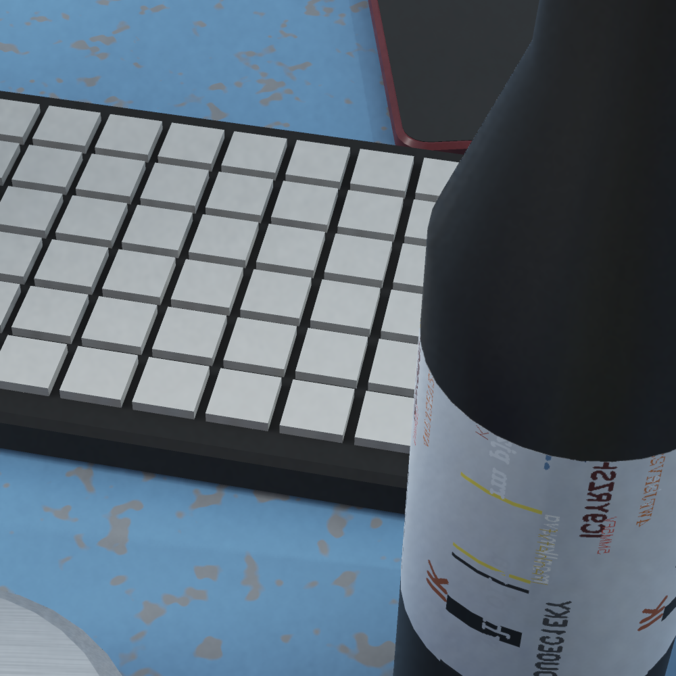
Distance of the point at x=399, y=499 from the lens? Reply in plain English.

The depth at the point at x=399, y=499 is 43 centimetres.

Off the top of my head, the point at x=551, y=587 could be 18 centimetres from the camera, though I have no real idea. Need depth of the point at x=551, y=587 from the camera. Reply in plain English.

The depth of the point at x=551, y=587 is 32 centimetres.

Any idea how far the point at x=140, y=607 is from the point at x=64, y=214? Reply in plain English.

The distance from the point at x=140, y=607 to the point at x=64, y=214 is 13 centimetres.

